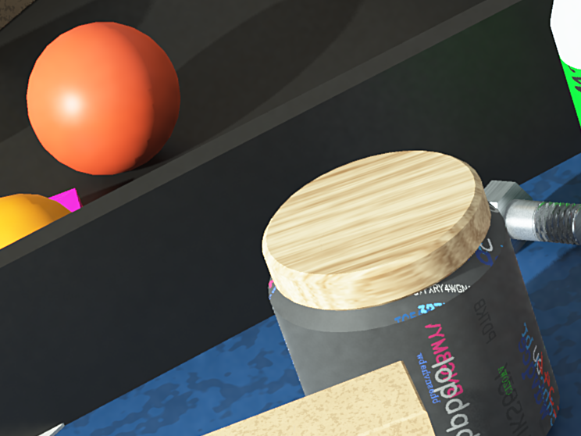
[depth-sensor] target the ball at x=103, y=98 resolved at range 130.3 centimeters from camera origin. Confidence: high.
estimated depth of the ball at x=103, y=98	130.3 centimeters
